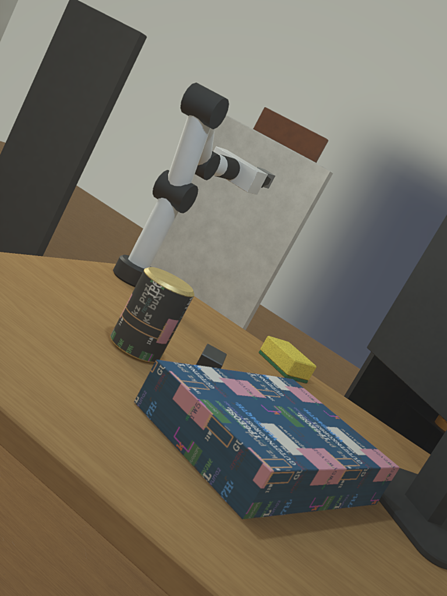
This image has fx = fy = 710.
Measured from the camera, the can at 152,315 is 904 mm away.
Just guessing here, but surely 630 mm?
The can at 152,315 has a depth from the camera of 904 mm.
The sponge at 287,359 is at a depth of 1197 mm.
